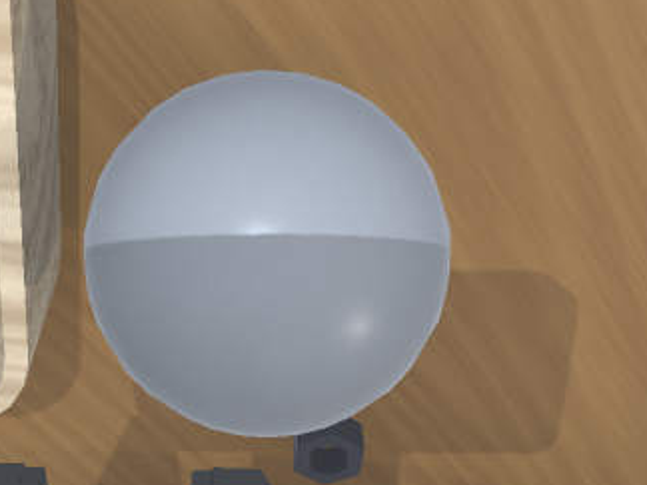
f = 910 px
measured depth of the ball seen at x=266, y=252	10.1 centimeters
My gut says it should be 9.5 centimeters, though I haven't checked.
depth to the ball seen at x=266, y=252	10.1 centimeters
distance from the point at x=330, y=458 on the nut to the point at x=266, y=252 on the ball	9.3 centimeters
